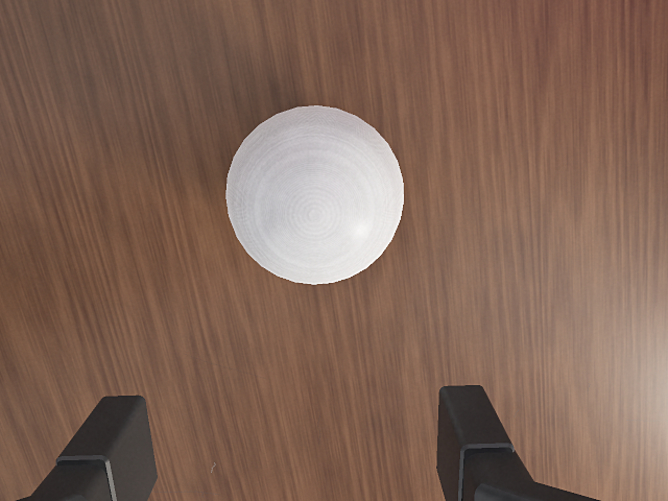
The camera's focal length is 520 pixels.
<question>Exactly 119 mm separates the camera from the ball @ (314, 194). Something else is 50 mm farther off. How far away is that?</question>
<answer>169 mm</answer>
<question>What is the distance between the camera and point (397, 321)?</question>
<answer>181 mm</answer>
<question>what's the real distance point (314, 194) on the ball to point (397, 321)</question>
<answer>77 mm</answer>
